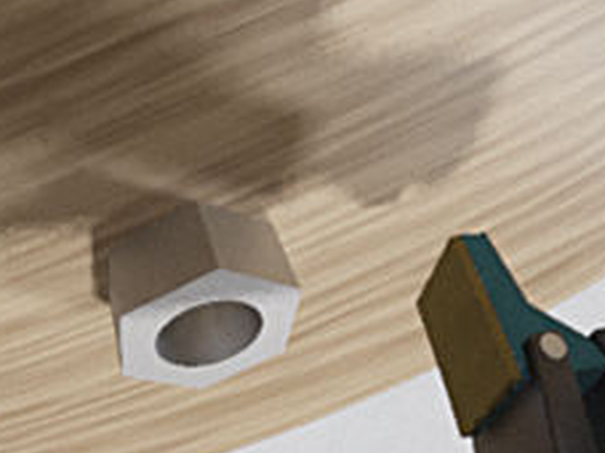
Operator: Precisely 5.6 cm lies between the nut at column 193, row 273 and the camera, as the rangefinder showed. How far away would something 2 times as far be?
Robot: 11.2 cm.
